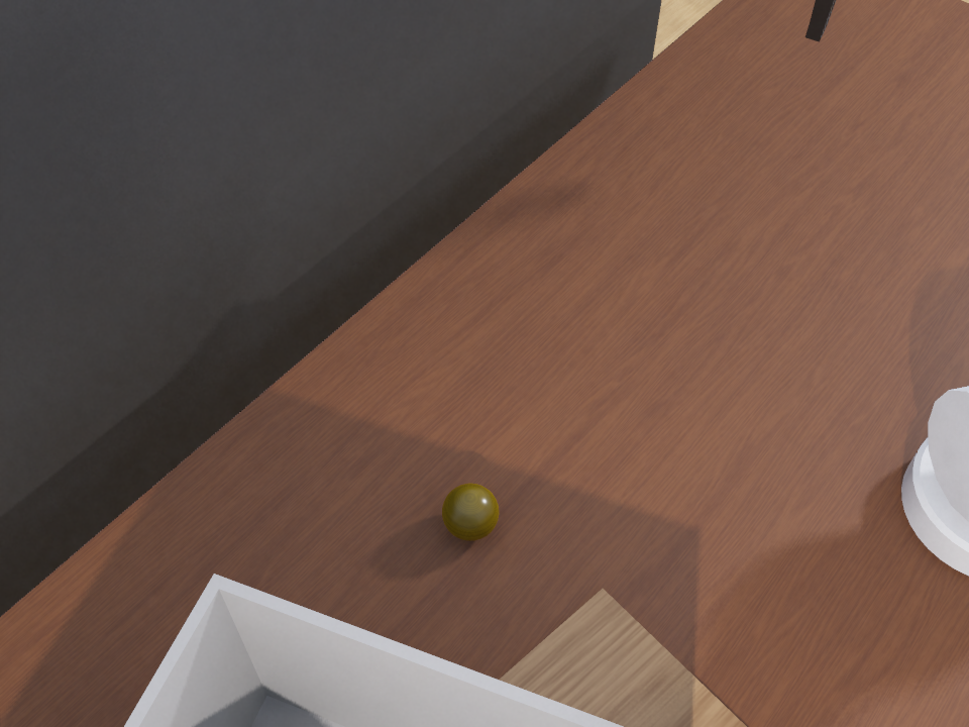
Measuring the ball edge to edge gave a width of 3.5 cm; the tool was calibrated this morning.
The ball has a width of 3.5 cm.
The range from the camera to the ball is 65.8 cm.
